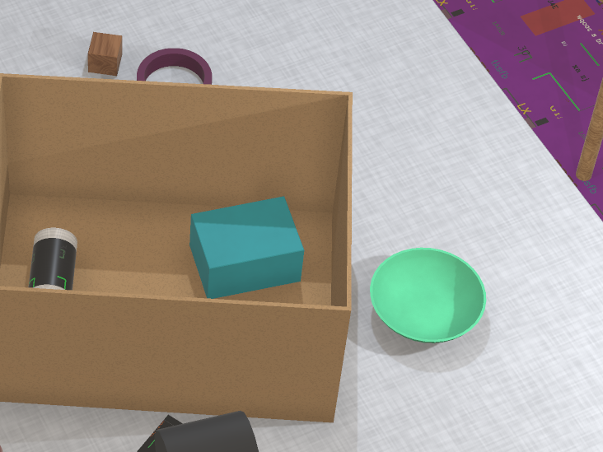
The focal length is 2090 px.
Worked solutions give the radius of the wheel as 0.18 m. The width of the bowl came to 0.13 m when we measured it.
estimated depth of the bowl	2.39 m.
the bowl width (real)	0.13 m.
